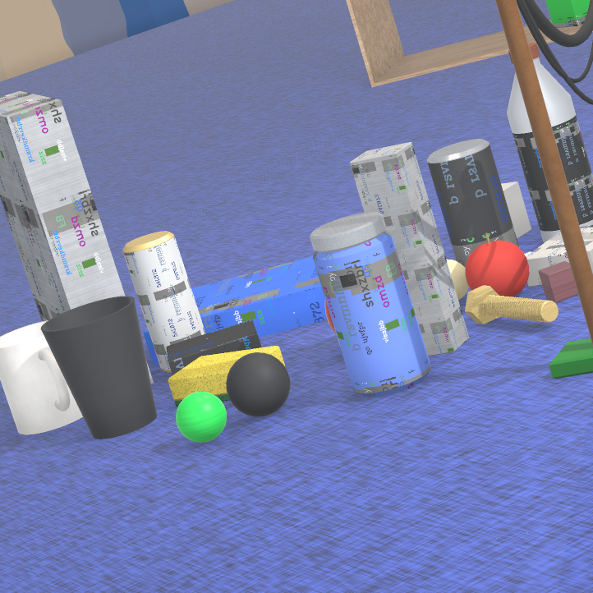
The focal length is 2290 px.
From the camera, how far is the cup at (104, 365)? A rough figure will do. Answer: The depth is 7 ft.
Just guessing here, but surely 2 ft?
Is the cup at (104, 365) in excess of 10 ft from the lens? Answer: no
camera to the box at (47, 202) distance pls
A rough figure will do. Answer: It's roughly 7 ft from the lens.
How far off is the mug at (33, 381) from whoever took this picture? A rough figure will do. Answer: The mug at (33, 381) sits about 7 ft away.
